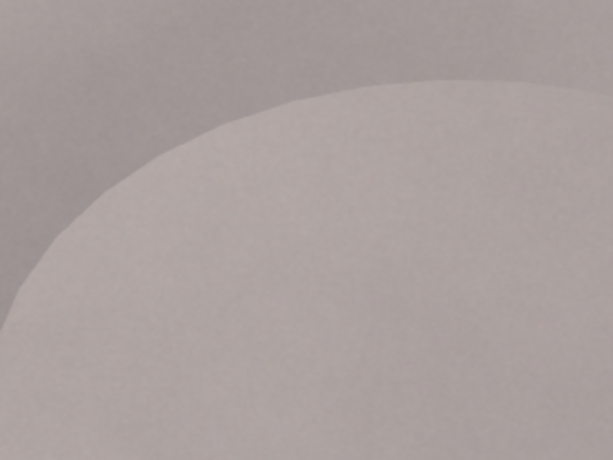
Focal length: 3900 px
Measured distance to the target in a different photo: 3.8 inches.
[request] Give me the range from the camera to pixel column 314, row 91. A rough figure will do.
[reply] 24 inches
